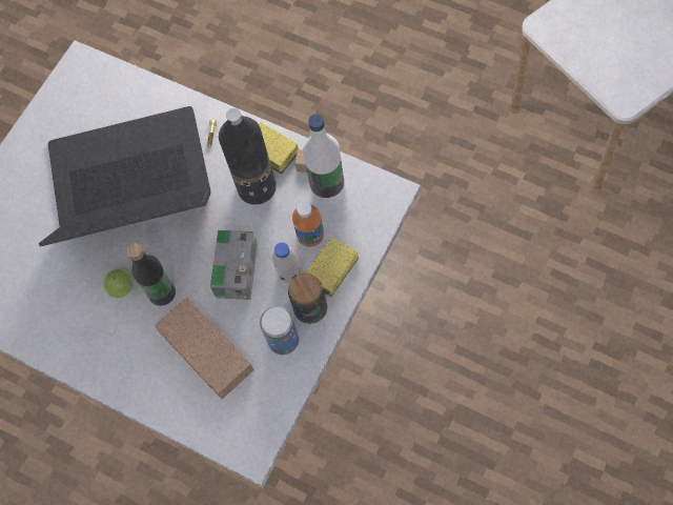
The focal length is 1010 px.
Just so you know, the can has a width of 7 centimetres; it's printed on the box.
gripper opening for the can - 7 centimetres
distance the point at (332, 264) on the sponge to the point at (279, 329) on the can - 25 centimetres
